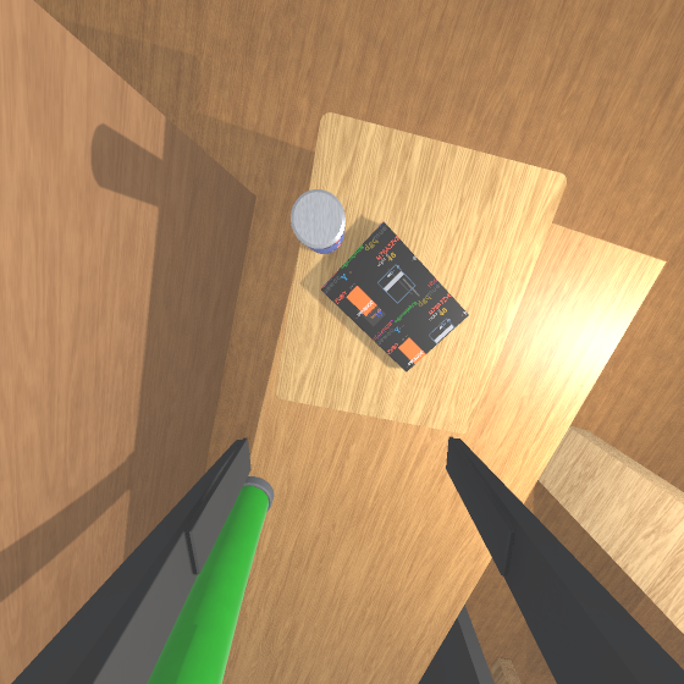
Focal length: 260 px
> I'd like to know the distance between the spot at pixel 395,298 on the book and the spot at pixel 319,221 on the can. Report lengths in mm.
187 mm
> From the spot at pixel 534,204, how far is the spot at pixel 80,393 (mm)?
863 mm
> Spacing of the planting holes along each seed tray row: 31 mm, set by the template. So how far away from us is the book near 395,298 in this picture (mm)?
441 mm
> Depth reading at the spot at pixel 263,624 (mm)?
677 mm
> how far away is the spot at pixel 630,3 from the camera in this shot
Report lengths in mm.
915 mm
